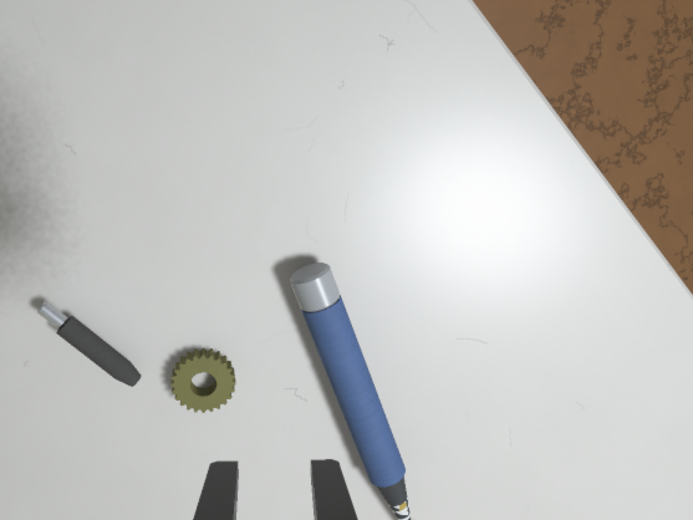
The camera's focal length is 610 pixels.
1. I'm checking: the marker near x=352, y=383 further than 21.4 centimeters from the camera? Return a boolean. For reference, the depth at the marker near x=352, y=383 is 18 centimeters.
False.
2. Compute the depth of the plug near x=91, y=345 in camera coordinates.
16.6 centimeters.
